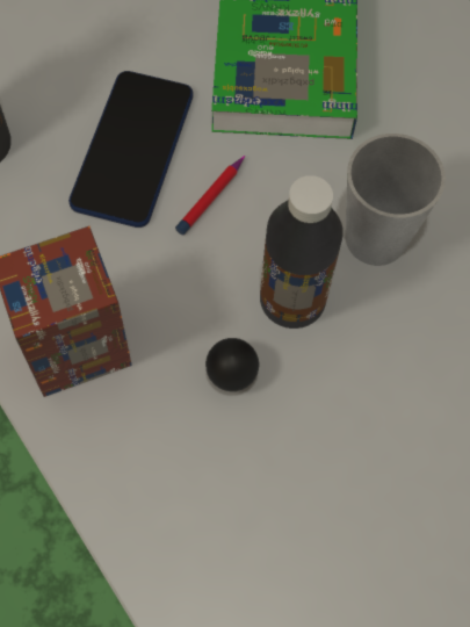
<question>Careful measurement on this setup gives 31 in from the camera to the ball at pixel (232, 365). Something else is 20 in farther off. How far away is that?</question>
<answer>51 in</answer>
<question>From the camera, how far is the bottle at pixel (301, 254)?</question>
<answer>Approx. 28.6 in</answer>
